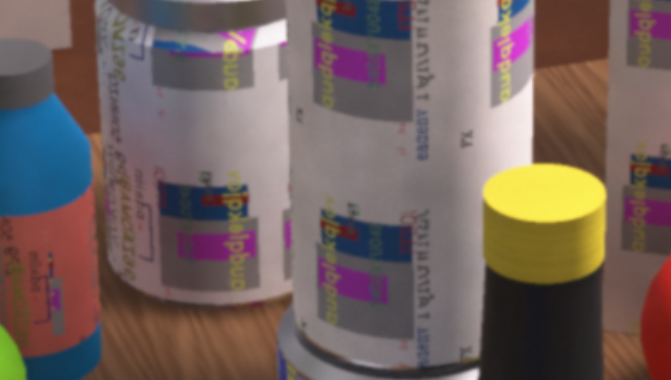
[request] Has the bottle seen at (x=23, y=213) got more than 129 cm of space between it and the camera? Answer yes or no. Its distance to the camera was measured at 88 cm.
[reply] No.
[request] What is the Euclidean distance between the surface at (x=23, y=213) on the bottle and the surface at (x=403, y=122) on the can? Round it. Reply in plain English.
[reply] The vector from the surface at (x=23, y=213) on the bottle to the surface at (x=403, y=122) on the can has a length of 24 cm.
